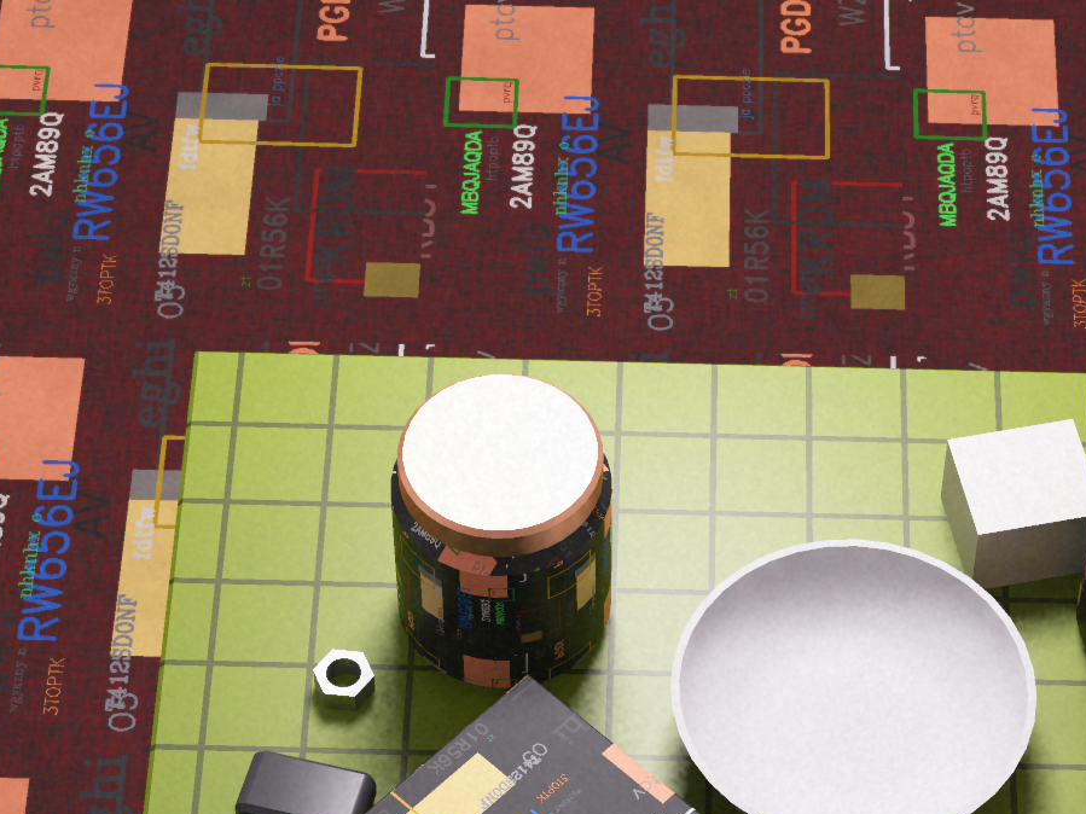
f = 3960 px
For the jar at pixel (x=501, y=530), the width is 0.08 m.
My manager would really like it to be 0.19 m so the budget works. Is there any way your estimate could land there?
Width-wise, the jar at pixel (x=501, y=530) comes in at 0.08 m.
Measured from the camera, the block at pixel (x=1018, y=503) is 1.45 m away.
